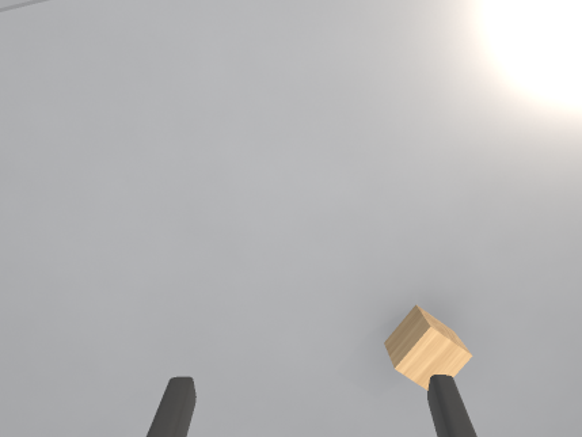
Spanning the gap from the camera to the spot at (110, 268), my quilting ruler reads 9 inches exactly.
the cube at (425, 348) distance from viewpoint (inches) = 8
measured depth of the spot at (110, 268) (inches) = 9
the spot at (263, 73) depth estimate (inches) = 8
